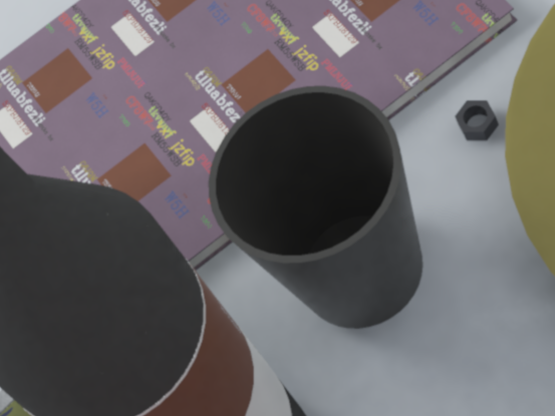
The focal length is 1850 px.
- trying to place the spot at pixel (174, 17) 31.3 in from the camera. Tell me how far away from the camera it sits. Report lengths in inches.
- 34.6 in
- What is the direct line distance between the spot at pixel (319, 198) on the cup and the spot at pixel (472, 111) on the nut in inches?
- 3.2 in
